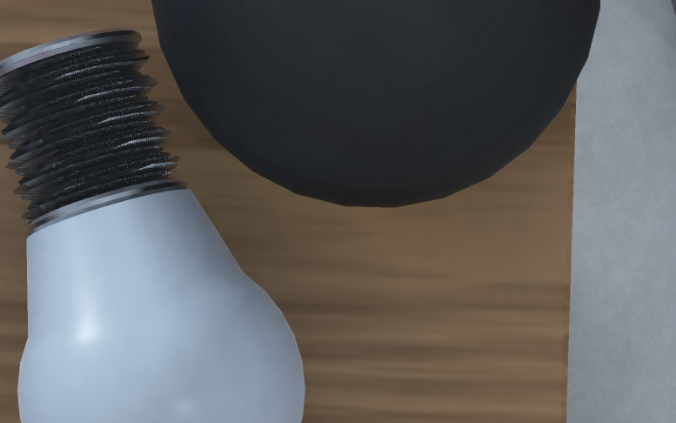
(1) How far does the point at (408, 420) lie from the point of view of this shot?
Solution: ~43.9 cm
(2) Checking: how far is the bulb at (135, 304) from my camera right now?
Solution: ~40.1 cm
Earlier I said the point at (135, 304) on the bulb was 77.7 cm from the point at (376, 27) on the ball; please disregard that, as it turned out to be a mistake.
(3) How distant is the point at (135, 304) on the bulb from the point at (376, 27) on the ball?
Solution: ~5.6 cm
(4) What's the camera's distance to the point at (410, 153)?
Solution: ~39.1 cm
